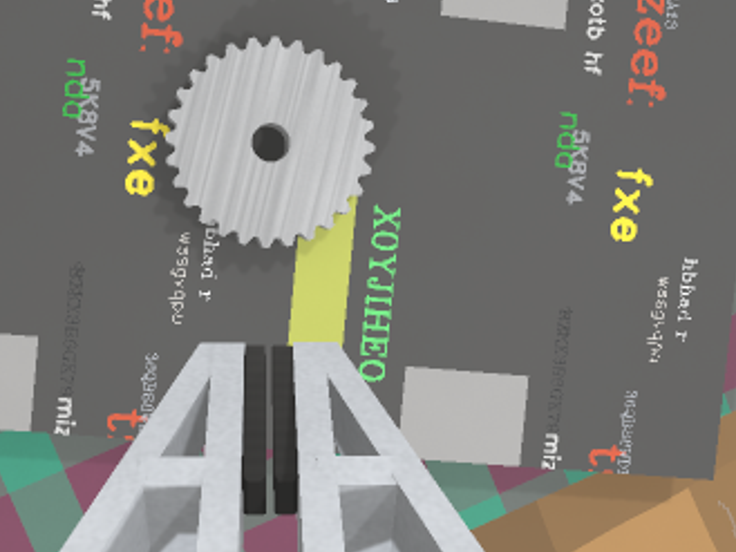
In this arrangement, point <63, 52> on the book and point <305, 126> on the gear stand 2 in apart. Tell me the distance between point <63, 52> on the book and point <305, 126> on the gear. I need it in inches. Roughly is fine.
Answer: 2
